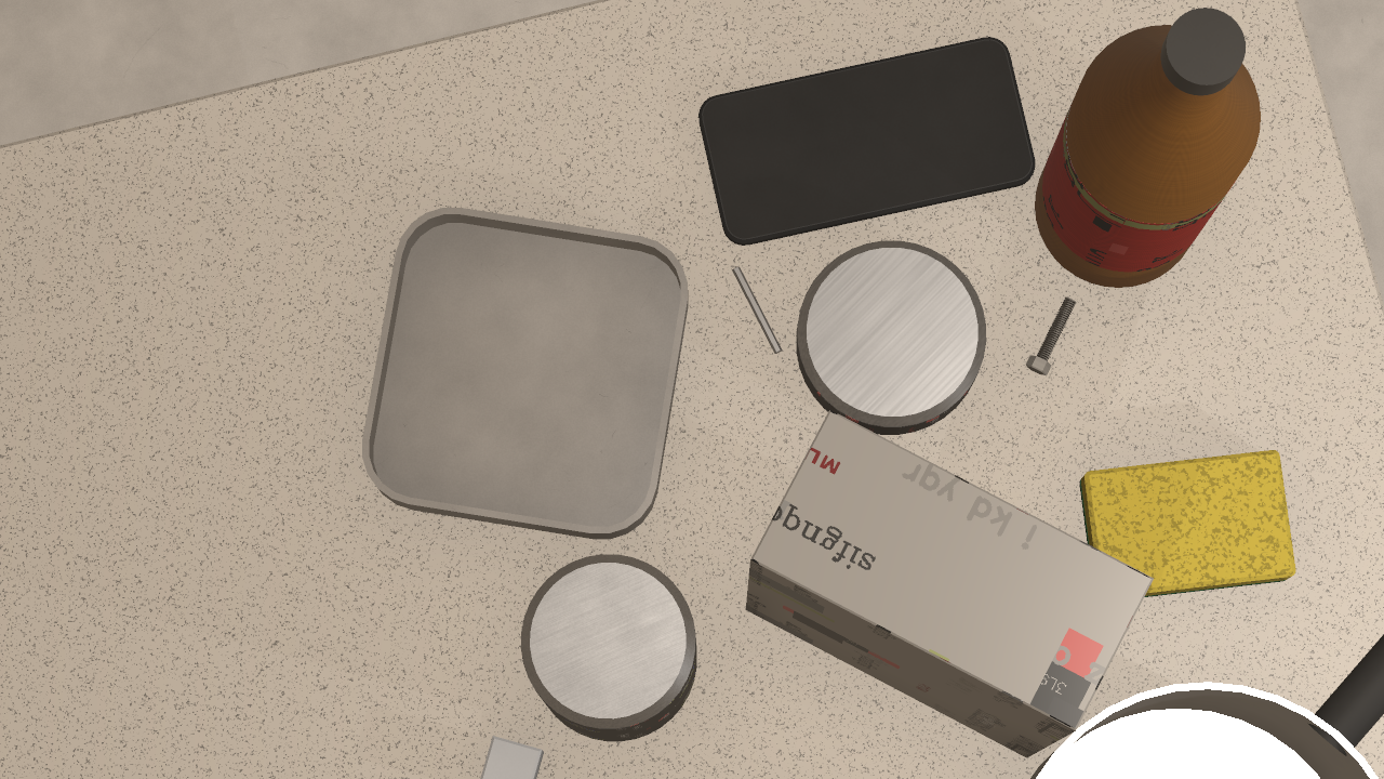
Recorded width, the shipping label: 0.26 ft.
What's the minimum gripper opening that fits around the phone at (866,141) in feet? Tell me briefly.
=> 0.2 ft or so.
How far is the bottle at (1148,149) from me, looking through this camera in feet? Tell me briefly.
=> I'd estimate 4.7 ft.
